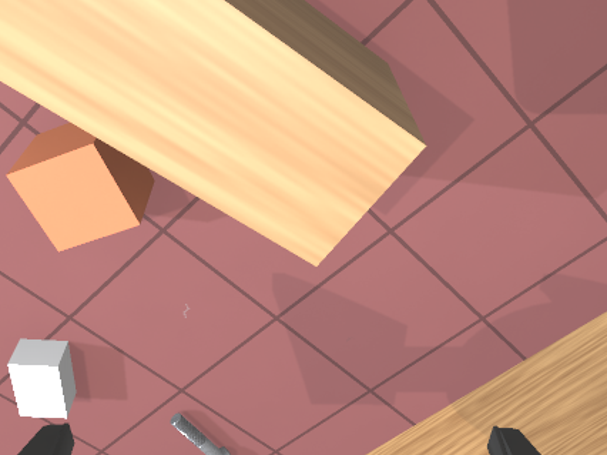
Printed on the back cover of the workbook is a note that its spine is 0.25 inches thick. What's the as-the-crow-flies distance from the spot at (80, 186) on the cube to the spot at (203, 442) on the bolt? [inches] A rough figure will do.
6
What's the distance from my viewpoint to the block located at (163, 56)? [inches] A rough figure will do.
5
